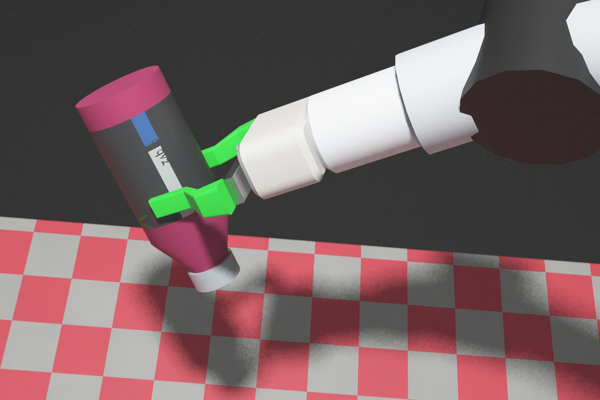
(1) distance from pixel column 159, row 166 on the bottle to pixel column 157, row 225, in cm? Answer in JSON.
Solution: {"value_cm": 3.7}
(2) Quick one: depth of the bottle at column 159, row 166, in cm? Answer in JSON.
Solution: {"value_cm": 45.5}
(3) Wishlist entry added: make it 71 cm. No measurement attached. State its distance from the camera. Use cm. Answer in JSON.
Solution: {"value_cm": 45.5}
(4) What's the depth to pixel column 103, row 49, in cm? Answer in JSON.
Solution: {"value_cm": 198.1}
